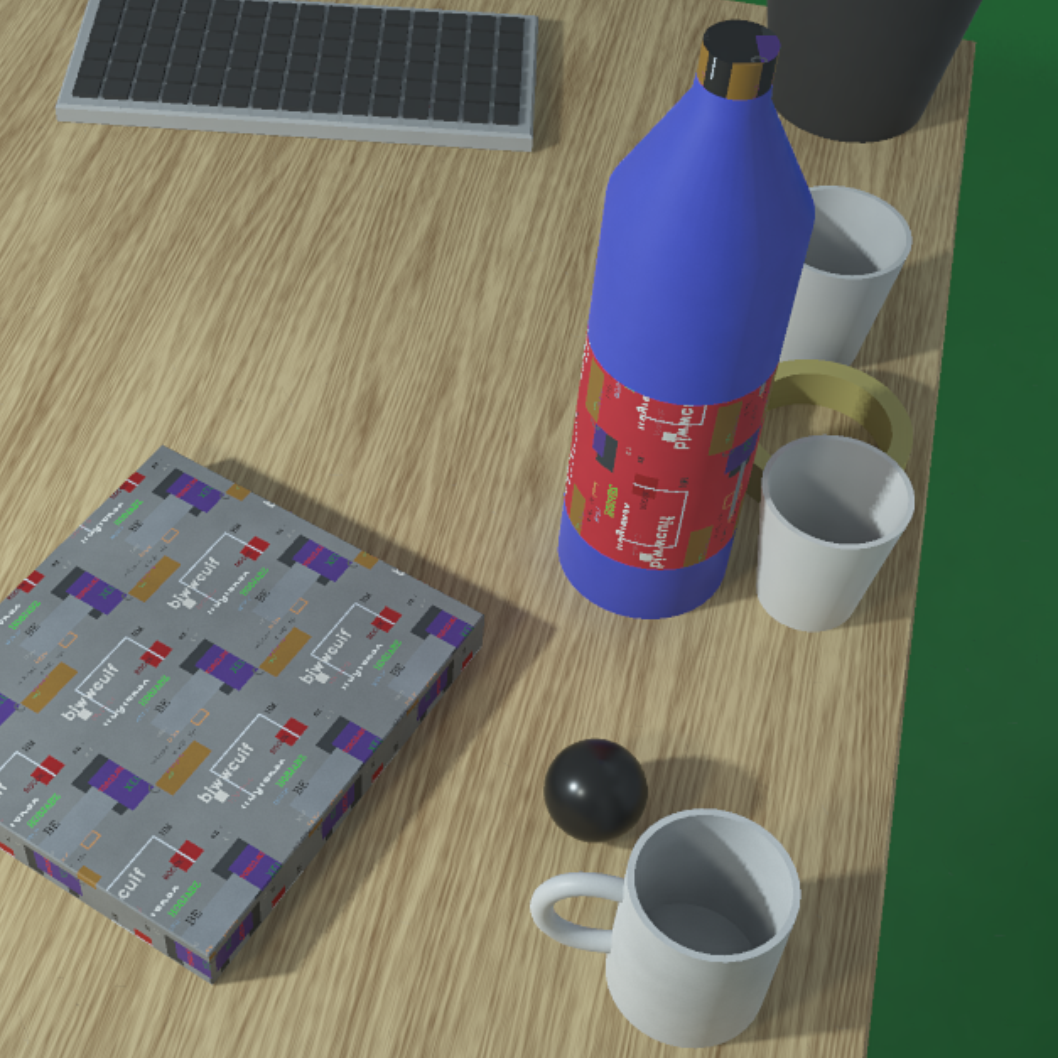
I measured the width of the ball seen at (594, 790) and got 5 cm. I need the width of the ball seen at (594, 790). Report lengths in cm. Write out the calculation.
Physical span = 5.0 cm (given)
Answer: 5.0 cm
